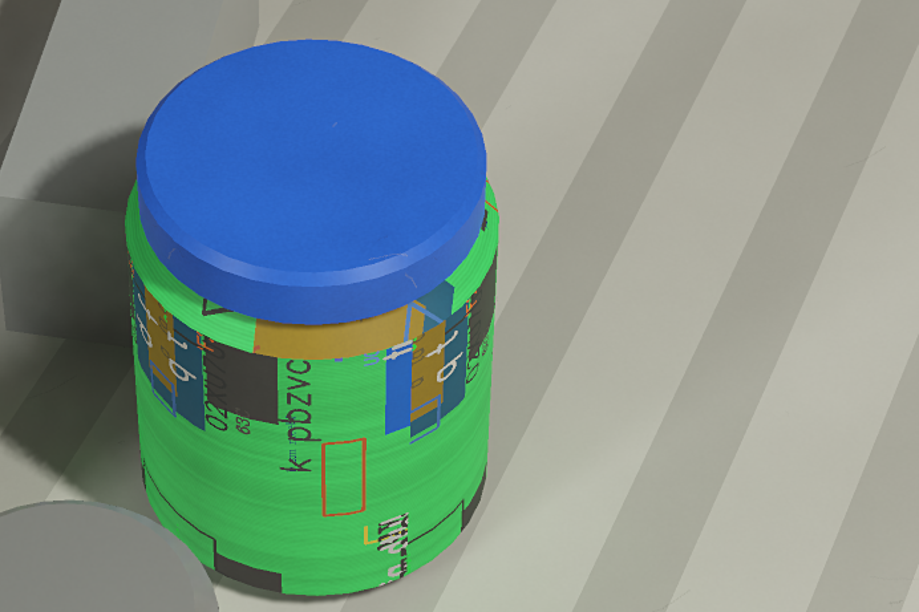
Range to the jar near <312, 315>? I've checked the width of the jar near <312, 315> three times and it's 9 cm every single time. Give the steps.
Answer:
Physical span: about 9.0 cm (your figure)
Endpoints: (132, 317), (493, 317)
Apparent span = 493 - 132 = 361 px
Focal length: about 3030 px
Distance = focal length * physical span / apparent span = 3030 * 9.0 / 361 = 75.5 cm
